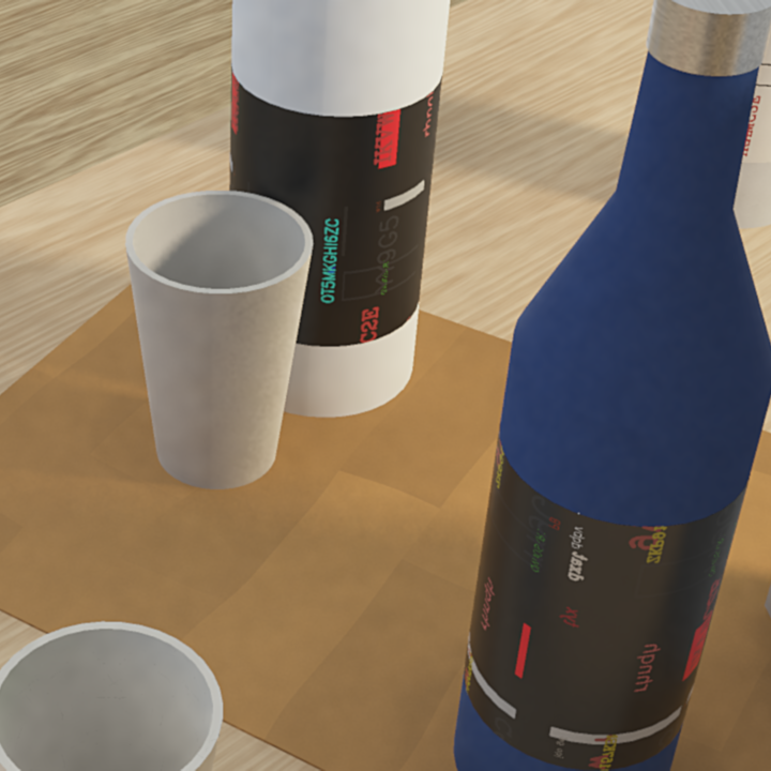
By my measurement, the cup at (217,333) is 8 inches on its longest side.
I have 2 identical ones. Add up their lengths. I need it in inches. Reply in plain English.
That comes to 16 inches.

